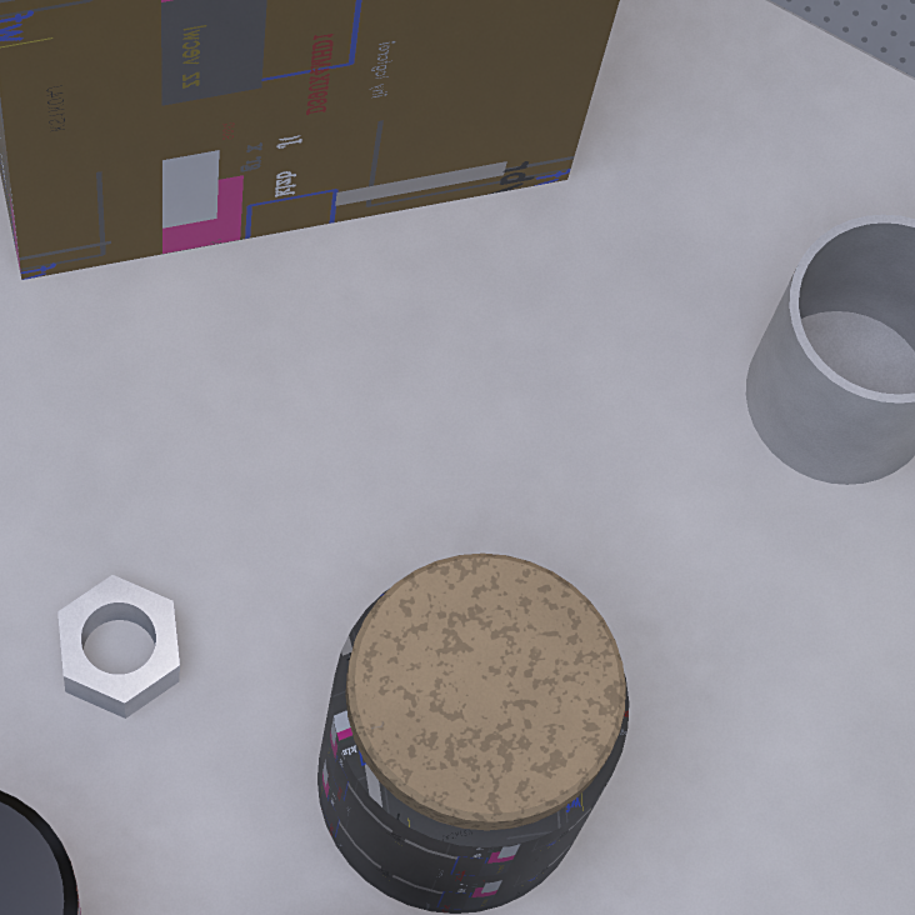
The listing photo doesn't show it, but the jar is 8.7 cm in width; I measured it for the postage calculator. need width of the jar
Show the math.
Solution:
Physical size = 8.7 cm (as stated)
There's nothing to calculate: the width is 8.7 cm.
